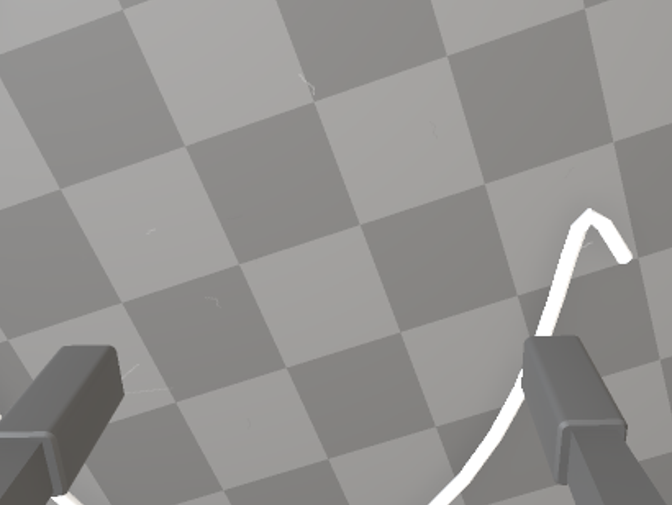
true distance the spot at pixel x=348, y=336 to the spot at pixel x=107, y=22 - 12.3 centimeters
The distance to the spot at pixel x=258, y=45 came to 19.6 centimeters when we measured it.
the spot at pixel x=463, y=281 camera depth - 22.4 centimeters
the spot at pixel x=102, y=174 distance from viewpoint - 21.3 centimeters
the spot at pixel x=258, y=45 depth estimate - 19.6 centimeters
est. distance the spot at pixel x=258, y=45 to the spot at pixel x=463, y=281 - 9.9 centimeters
